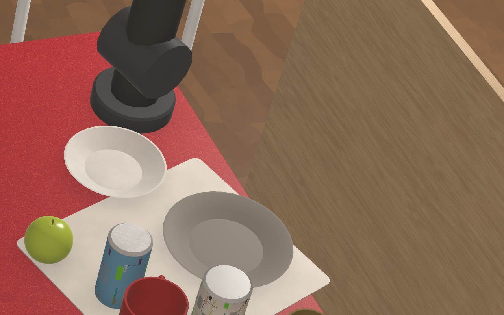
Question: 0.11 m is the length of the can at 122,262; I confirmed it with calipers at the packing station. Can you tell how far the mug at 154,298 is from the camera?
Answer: 2 m

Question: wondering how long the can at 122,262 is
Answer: 0.11 m

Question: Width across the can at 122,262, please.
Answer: 0.05 m

